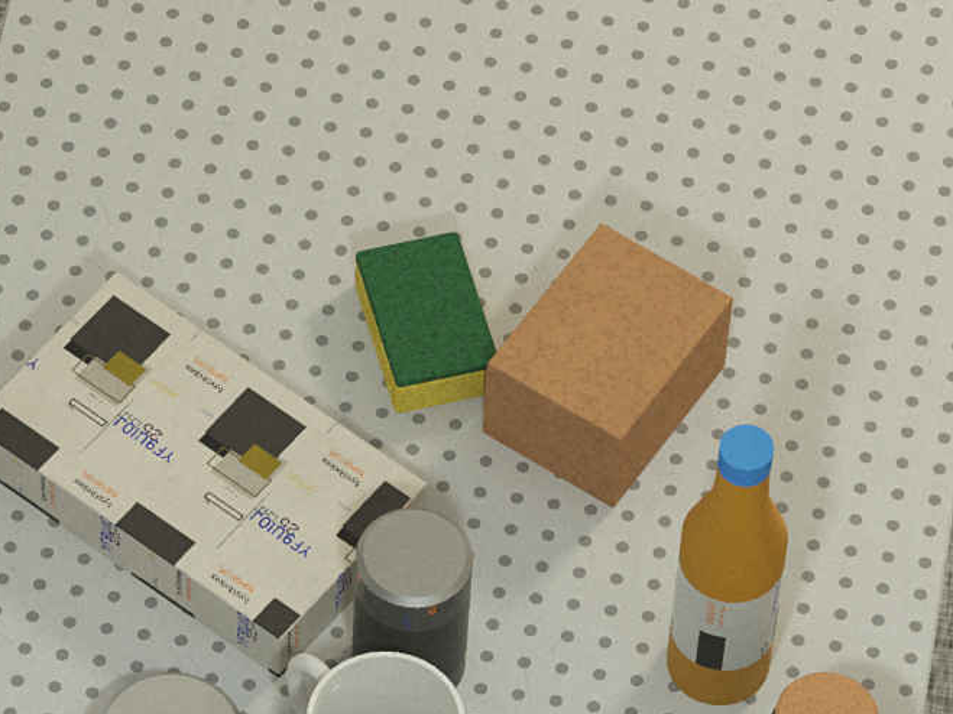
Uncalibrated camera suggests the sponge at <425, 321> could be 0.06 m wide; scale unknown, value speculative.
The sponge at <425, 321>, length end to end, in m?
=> approximately 0.1 m
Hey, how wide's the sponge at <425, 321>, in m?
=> approximately 0.07 m
